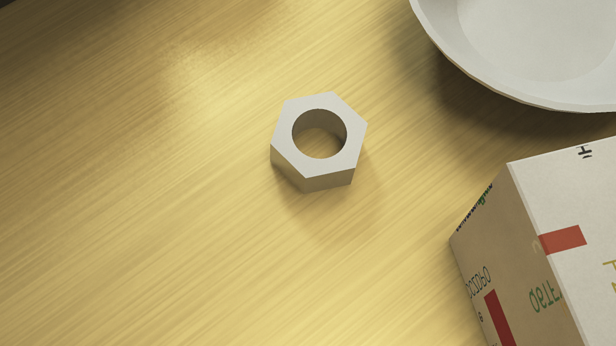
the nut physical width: 32 mm
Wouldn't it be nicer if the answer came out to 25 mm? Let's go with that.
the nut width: 32 mm
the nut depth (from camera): 286 mm
